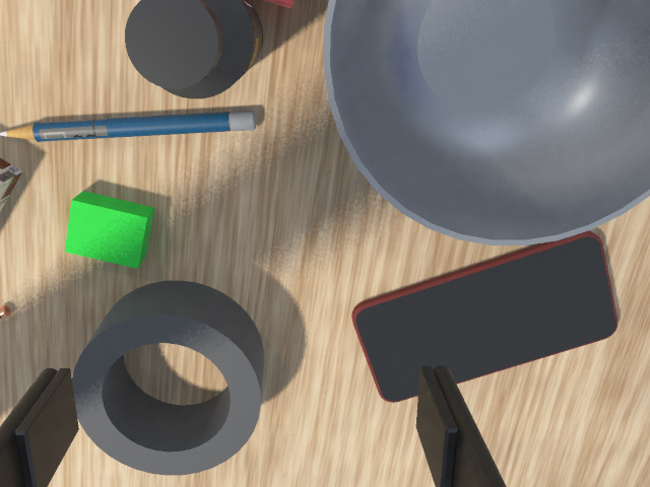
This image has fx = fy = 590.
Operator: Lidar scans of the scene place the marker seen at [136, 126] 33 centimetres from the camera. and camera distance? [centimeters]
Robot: 33 cm
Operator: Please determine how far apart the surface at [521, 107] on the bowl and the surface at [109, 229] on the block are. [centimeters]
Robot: About 24.8 cm
